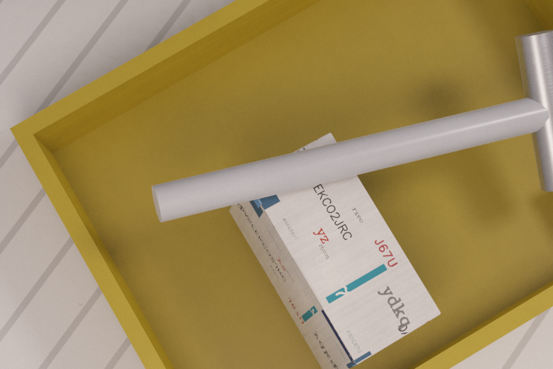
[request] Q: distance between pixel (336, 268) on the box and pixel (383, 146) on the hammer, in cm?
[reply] I'd say 8.7 centimetres.
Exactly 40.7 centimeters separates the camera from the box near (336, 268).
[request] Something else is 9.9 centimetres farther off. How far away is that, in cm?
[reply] That comes to 50.6 centimetres.
